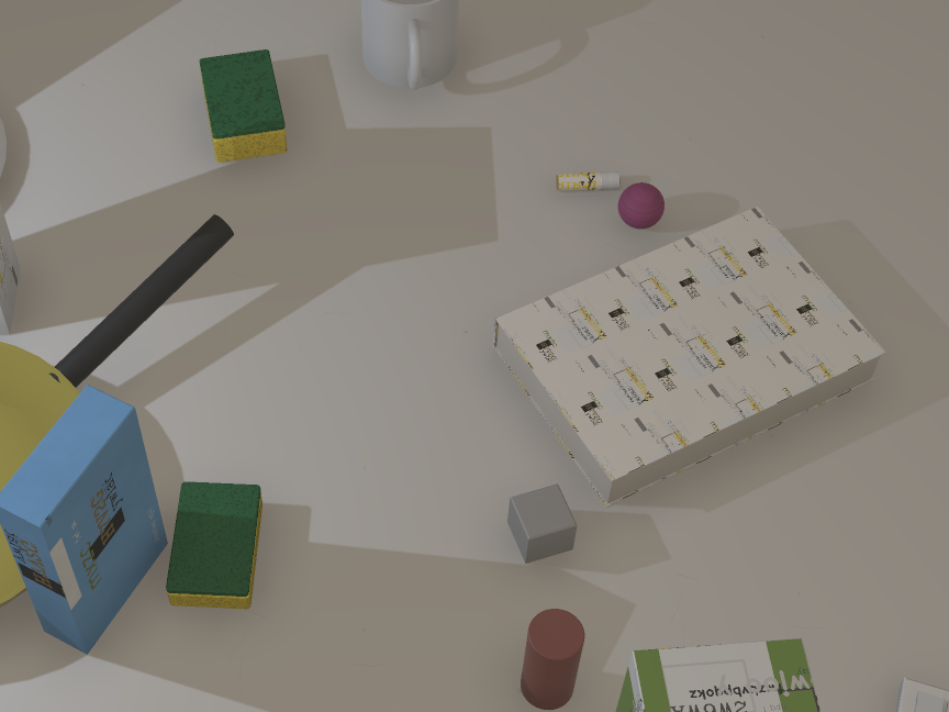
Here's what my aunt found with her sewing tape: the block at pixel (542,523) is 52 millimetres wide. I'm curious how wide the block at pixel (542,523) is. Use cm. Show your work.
Actual span ≈ 5.2 cm (your figure)
No estimate is needed, so the answer is 5.2 cm.
